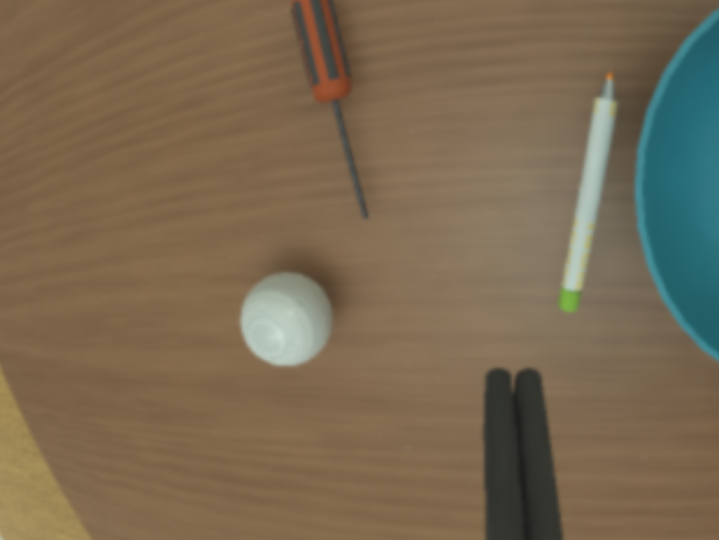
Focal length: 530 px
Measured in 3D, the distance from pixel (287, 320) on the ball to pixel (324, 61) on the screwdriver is 14.2 centimeters.
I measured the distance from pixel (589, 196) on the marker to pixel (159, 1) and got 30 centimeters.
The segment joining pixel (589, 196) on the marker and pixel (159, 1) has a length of 30 centimeters.
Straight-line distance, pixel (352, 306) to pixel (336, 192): 7.4 centimeters.
